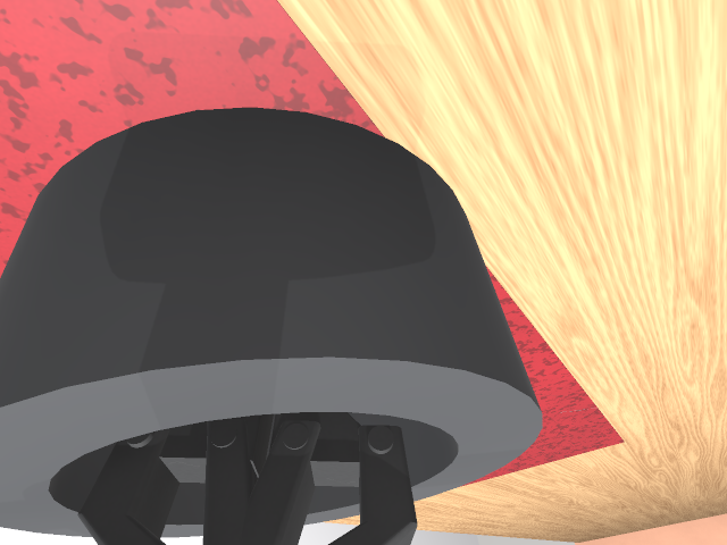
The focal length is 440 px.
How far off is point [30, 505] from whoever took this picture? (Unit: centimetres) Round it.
8 cm
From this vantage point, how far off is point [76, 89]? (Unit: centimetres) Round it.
7 cm
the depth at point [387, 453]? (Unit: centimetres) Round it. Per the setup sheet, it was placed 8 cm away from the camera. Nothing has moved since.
8 cm
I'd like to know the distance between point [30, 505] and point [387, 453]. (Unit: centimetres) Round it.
7 cm
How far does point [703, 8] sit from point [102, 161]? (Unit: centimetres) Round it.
11 cm
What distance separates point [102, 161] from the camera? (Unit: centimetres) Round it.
7 cm
